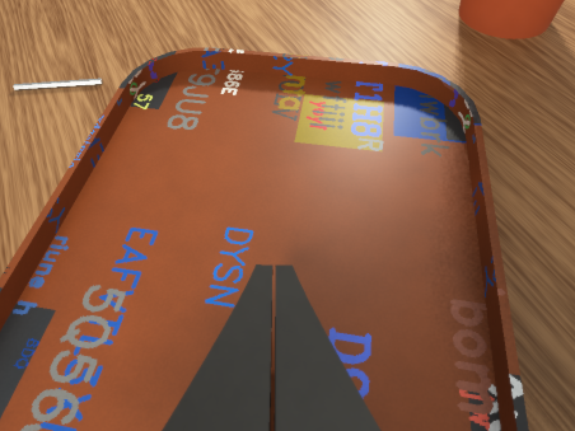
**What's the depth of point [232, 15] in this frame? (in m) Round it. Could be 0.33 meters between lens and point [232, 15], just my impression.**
~0.27 meters

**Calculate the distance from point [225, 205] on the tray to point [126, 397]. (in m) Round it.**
~0.08 meters

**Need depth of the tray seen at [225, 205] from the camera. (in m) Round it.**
~0.18 meters

